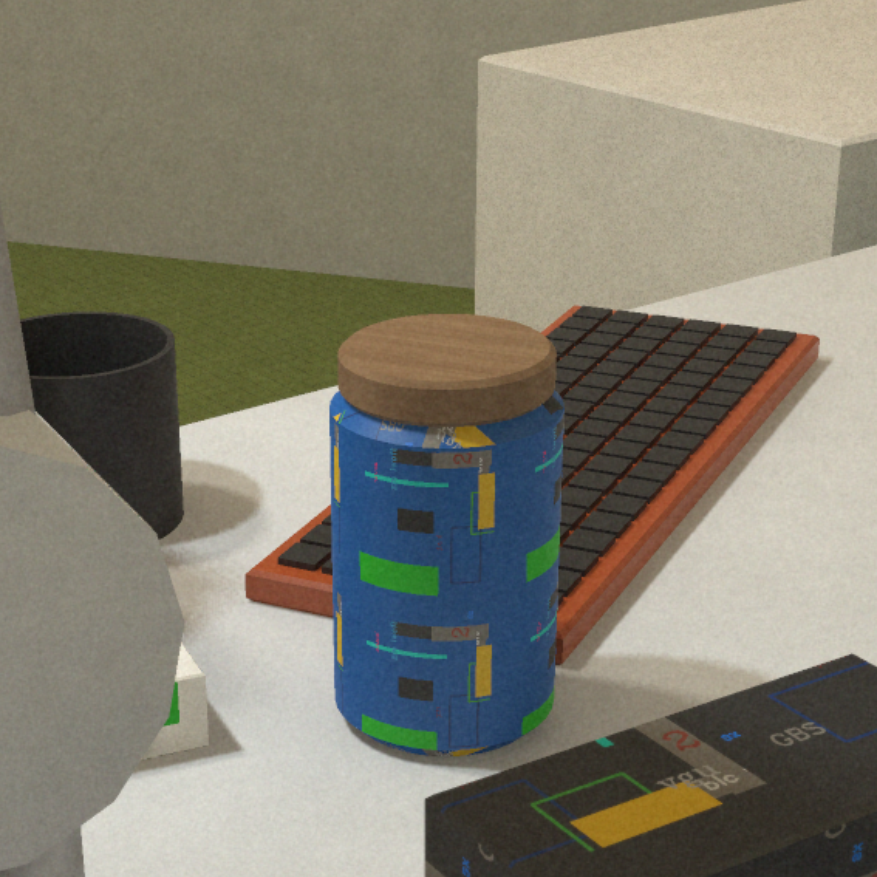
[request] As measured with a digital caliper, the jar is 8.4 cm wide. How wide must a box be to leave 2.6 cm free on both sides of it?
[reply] That would be 13.6 cm.
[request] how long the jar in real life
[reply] 16.6 cm.
